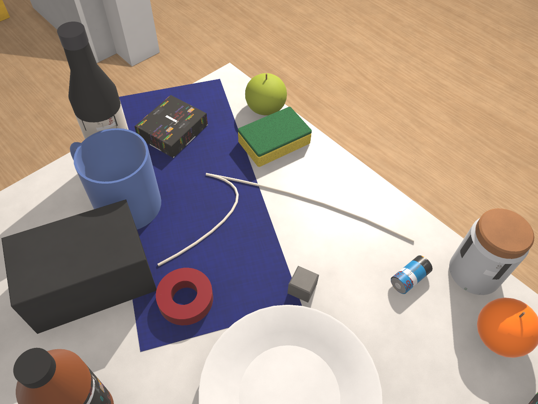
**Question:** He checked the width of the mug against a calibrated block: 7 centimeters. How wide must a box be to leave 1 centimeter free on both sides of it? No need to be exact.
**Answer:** That comes to 9 centimeters.

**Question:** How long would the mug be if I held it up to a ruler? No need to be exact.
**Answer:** It's 11 centimeters long.

